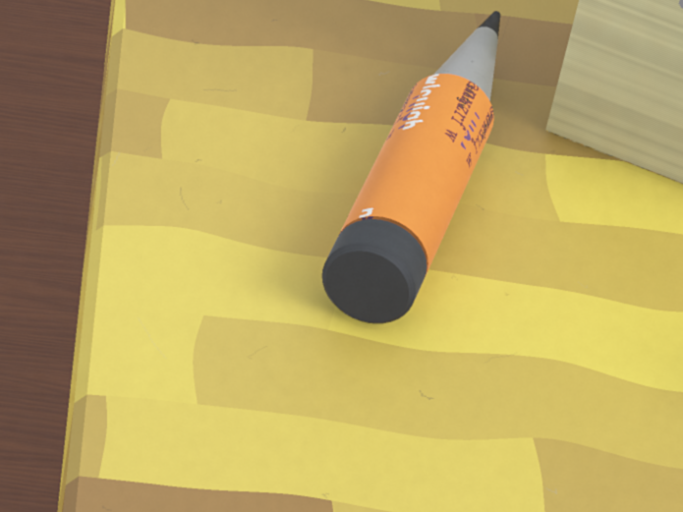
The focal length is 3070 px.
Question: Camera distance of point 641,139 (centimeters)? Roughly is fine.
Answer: 61cm

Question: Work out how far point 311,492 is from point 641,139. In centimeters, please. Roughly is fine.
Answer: 13cm

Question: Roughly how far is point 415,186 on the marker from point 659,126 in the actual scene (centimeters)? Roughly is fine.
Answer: 6cm

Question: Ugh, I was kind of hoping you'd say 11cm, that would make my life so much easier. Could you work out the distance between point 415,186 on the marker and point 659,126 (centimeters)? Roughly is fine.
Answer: 6cm

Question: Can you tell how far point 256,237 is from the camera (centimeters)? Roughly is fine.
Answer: 57cm

